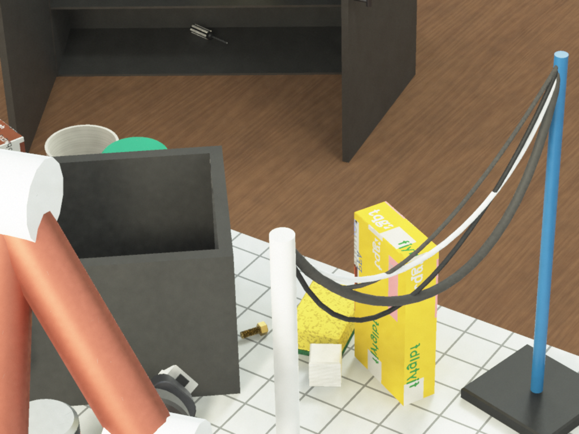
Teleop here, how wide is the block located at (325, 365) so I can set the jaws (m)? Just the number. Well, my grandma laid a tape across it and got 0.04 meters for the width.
0.04
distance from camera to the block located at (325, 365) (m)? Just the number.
2.15
